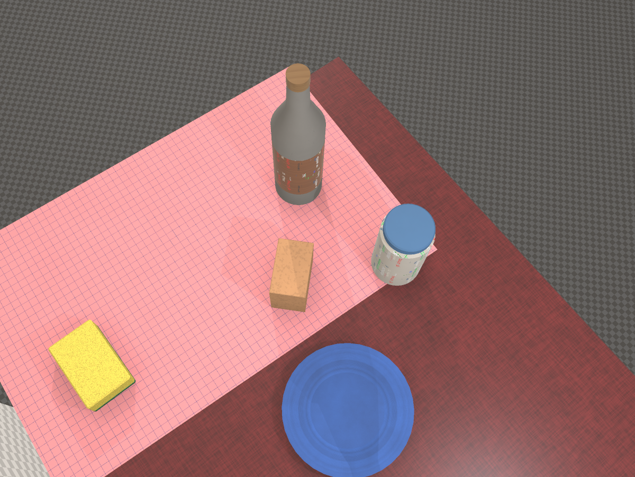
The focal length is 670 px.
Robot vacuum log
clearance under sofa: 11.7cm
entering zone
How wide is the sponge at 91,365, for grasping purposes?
Around 7.3cm across.
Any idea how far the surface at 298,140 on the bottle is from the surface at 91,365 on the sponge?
I'd say 42.6cm.
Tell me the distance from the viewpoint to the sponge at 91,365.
Close to 93.7cm.
